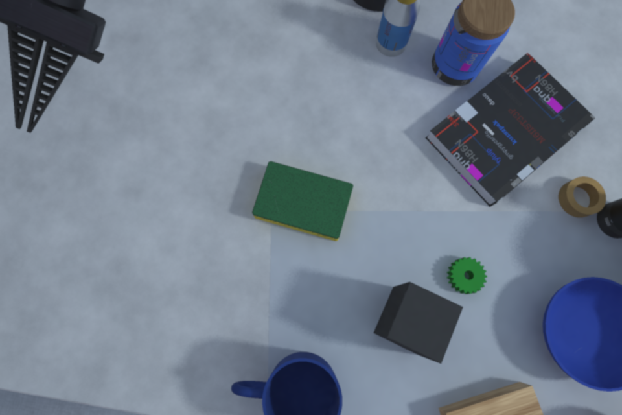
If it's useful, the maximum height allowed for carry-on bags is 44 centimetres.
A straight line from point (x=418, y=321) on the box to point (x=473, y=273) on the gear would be 13 centimetres long.
